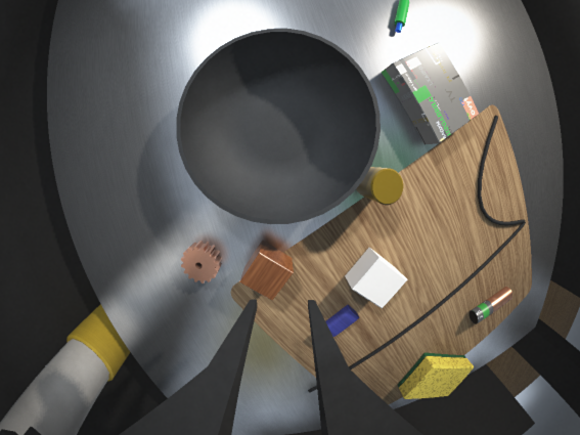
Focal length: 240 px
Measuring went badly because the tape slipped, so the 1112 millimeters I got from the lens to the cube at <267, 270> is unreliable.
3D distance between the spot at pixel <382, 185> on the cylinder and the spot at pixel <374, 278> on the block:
76 millimeters
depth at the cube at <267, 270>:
168 millimeters
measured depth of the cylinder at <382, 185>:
147 millimeters
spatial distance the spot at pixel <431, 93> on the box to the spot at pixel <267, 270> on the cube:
189 millimeters
